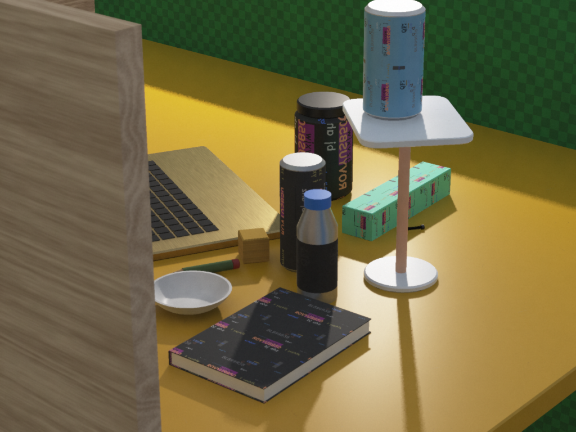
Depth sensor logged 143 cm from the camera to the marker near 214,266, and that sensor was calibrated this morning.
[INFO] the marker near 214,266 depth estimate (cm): 143
